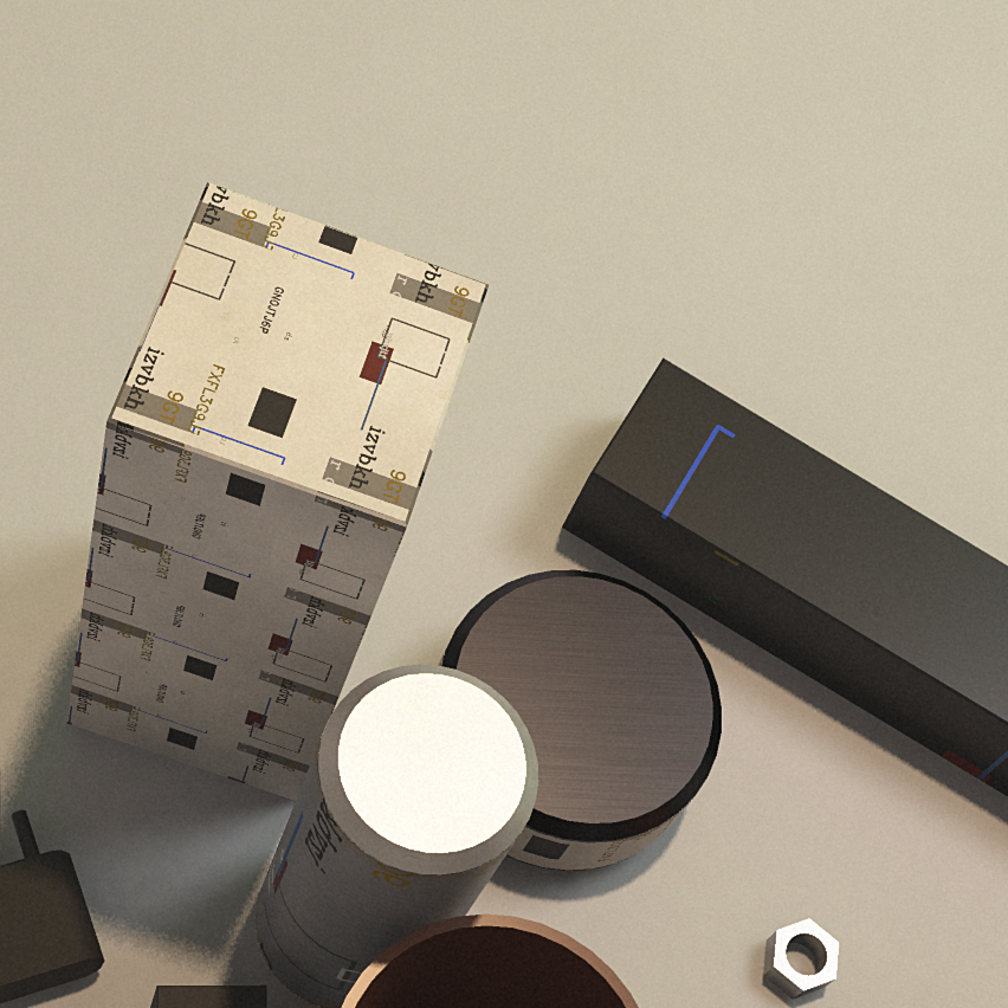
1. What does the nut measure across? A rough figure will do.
Approximately 2 cm.
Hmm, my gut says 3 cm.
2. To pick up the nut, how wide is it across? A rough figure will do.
Approximately 2 cm.
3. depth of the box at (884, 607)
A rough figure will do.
Approximately 72 cm.
